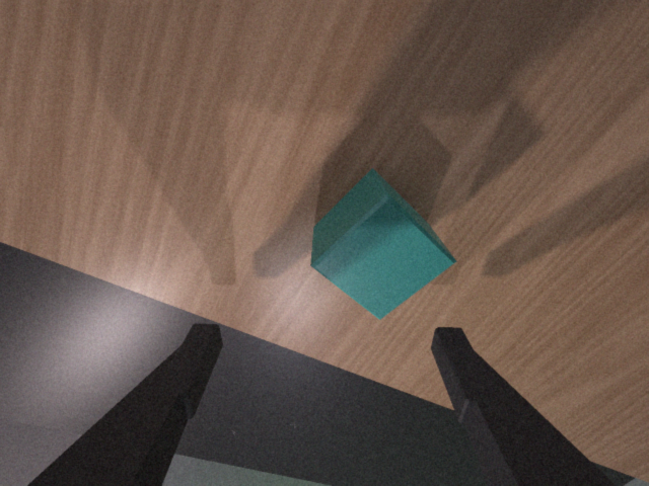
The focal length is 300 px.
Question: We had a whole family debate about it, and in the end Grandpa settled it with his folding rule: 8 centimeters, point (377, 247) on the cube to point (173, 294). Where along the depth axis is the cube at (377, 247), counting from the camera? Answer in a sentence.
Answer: The scene depth at the cube at (377, 247) is 7.3 centimeters.

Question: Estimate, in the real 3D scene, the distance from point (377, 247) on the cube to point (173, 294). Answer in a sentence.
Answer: The vector from point (377, 247) on the cube to point (173, 294) has a length of 8 centimeters.

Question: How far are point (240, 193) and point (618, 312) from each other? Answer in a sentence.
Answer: Measured in 3D, the distance from point (240, 193) to point (618, 312) is 14.4 centimeters.

